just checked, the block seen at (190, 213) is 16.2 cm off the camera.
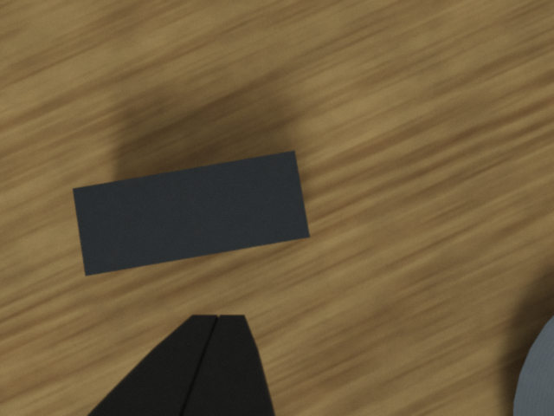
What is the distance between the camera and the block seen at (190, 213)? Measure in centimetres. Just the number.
16.2
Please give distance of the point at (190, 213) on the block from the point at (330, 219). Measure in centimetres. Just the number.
8.6
